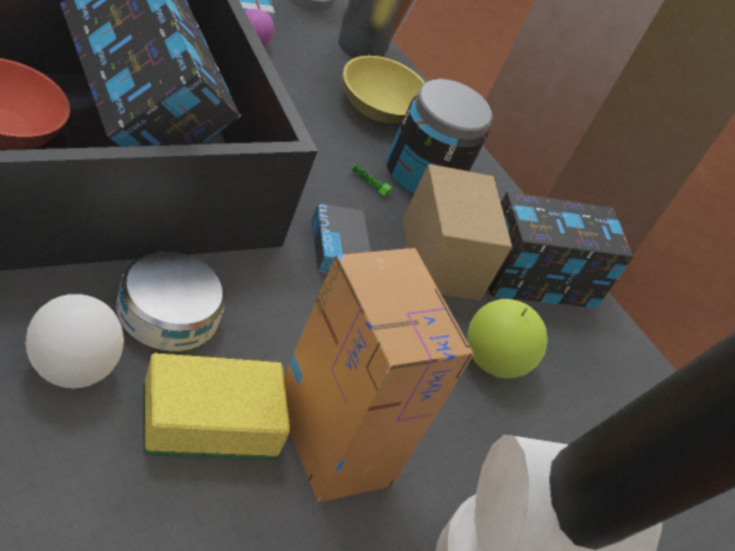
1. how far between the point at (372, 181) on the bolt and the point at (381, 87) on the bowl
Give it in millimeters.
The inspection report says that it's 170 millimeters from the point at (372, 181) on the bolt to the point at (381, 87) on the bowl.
170 millimeters
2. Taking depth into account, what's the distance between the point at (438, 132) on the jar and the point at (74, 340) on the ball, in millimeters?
434 millimeters
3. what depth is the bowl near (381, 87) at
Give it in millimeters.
1166 millimeters
